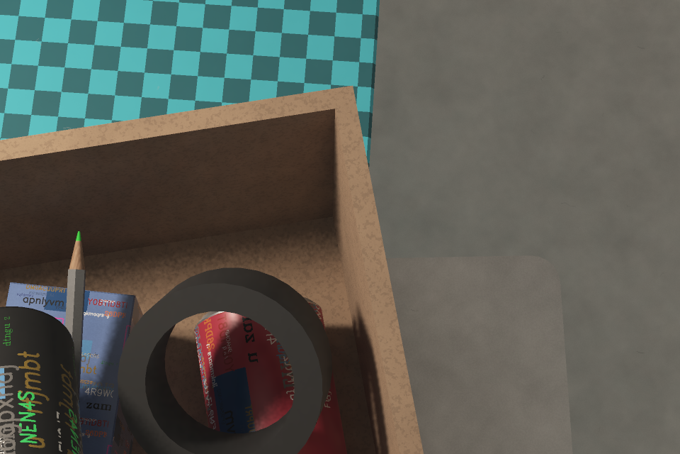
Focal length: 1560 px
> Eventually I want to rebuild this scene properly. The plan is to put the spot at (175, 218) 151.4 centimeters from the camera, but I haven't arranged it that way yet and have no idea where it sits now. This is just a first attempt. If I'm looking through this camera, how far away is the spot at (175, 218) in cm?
91.1 centimeters.
